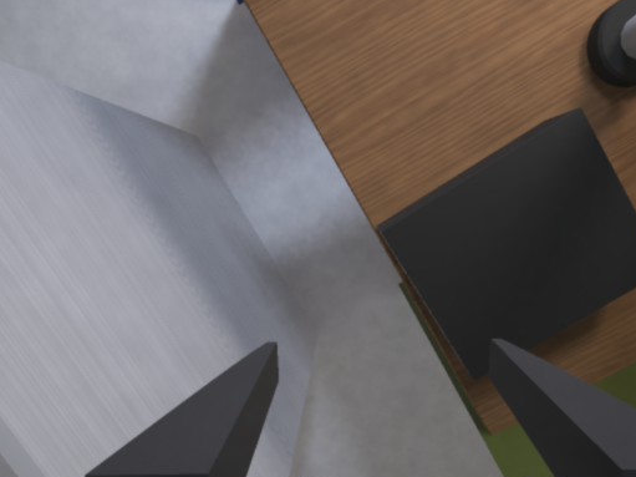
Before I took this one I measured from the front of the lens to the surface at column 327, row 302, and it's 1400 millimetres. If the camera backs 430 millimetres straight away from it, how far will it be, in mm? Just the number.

1830

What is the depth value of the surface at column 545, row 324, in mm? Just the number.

391

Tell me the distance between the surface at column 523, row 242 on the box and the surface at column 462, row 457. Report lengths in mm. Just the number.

1458

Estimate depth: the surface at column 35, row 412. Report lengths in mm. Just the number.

384

